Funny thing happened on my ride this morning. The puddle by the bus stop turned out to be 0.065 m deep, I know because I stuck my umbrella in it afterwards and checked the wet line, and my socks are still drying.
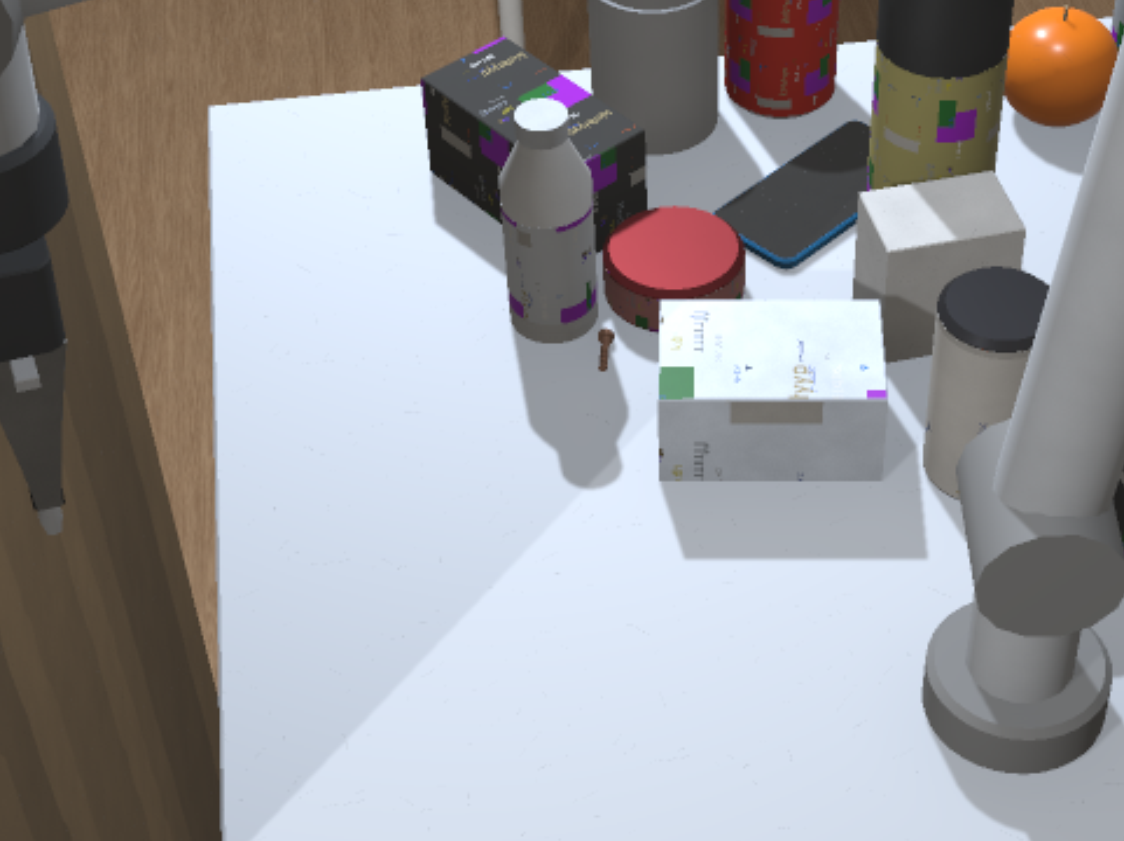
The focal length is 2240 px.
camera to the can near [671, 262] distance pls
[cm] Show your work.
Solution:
Real span ≈ 8.7 cm
Opposite edges: (603, 288), (738, 238)
Span in pixels = √((738 - 603)² + (288 - 238)²) = 144 px
Depth = focal length × real span / span in pixels = 2240 × 8.7 / 144 = 135.3 cm
